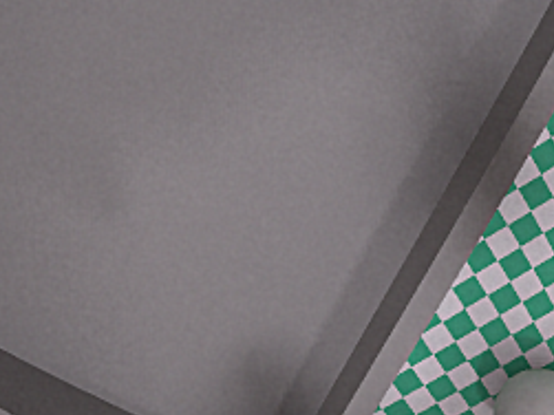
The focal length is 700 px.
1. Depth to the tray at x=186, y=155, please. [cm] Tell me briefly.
20.8 cm or so.
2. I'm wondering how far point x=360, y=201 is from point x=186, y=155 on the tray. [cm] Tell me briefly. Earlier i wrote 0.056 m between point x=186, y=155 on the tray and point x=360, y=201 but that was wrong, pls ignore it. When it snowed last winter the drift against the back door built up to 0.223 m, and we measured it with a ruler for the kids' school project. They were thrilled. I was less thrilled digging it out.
Just about 5.4 cm.
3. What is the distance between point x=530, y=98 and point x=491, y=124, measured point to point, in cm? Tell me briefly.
Roughly 2.3 cm in a straight line.
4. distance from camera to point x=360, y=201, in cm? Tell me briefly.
About 20.6 cm from the camera.
